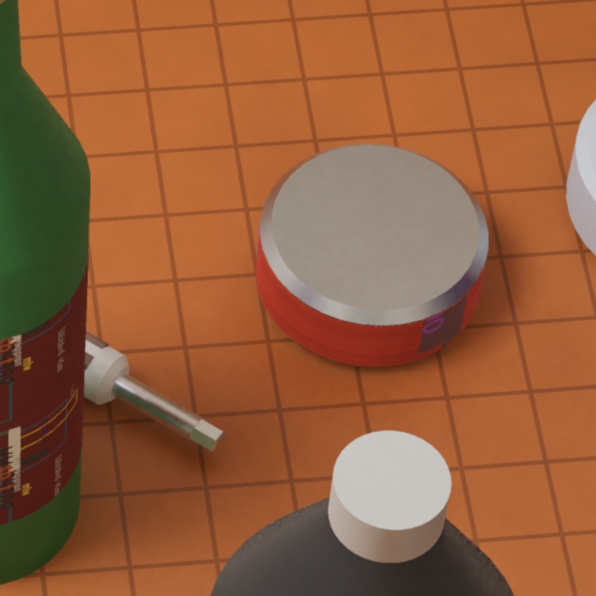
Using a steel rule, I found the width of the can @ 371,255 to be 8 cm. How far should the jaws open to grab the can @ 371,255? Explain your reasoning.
Real span ≈ 8.0 cm (as stated)
Answer: 8.0 cm
